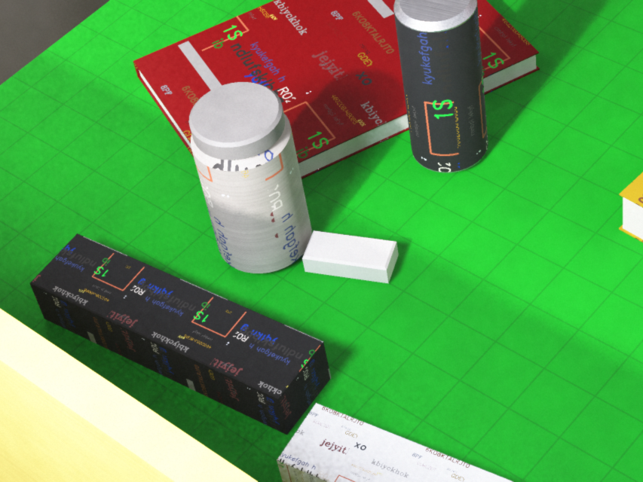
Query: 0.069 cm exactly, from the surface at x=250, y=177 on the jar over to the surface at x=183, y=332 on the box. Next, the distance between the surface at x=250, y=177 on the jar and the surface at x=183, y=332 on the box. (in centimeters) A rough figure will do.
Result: I think there's been a mix-up: it looks like 10 cm, not 0.069 cm.
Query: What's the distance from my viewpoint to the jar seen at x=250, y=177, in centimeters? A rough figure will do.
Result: It's 96 cm away.
